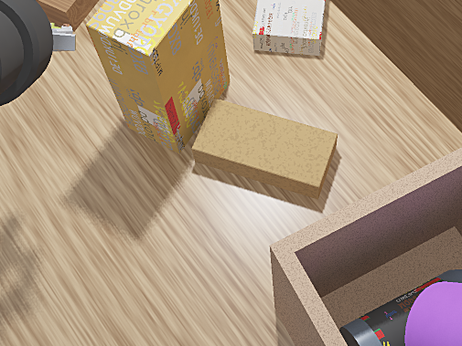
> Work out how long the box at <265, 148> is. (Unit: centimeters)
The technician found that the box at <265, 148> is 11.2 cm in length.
11.2
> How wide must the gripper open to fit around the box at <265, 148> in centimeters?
5.6
